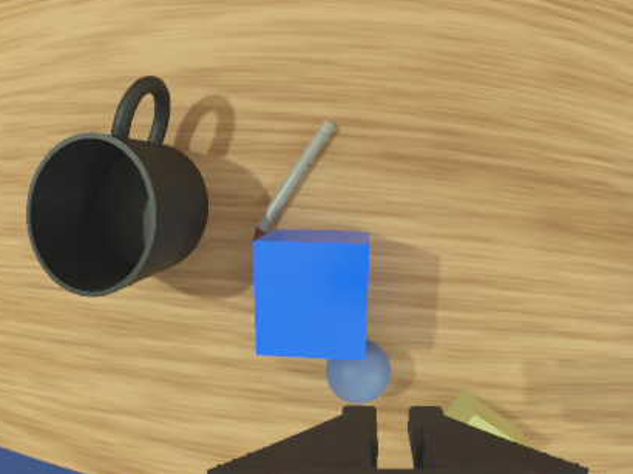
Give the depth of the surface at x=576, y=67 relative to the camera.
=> 25.3 cm
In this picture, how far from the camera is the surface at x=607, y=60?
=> 25 cm
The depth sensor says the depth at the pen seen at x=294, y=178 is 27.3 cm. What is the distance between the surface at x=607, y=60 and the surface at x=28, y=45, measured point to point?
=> 41.8 cm
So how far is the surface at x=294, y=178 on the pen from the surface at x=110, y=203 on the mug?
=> 12.8 cm
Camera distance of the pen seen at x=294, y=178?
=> 27.3 cm
